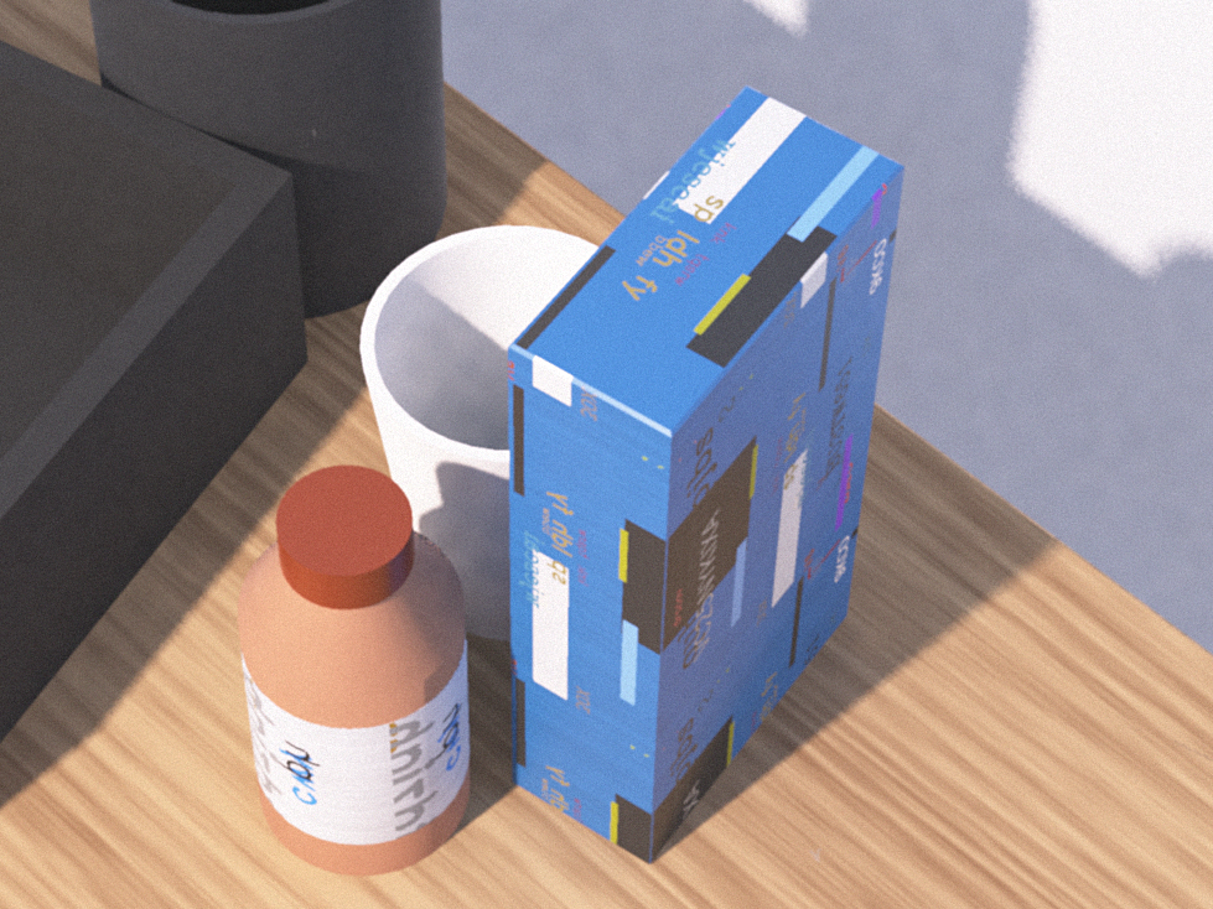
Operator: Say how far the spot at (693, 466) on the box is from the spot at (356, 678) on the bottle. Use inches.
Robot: 3.9in
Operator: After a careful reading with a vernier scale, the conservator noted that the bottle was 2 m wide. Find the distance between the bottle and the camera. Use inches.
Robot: 30.4in
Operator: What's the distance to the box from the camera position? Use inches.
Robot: 28.4in
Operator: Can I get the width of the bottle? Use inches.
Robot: I think there's been a mix-up: it looks like 2in, not 2 m.
